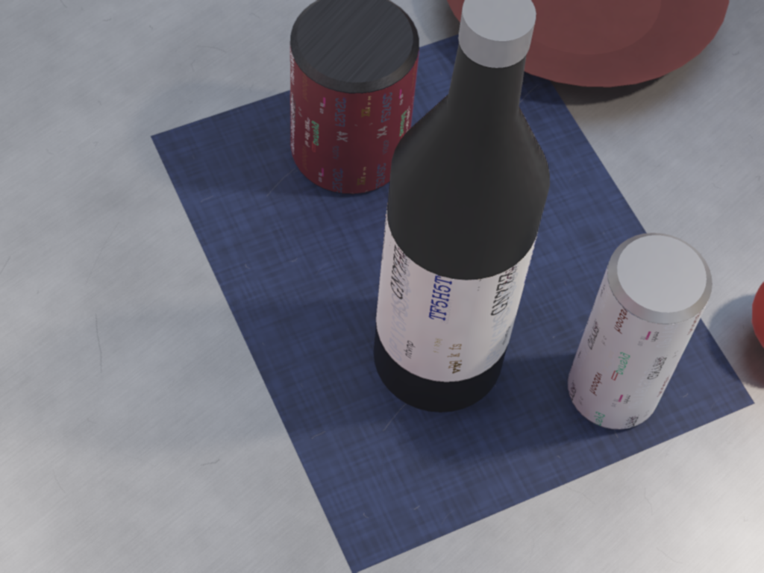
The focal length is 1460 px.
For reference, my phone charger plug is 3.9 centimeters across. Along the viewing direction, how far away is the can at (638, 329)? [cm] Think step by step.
Actual size ≈ 5.1 cm
Edges: (590, 314), (684, 348)
Apparent size = √((684 - 590)² + (348 - 314)²) = 100 px
Distance from the camera = focal length × actual size / apparent size = 1460 × 5.1 / 100 = 74.5 cm
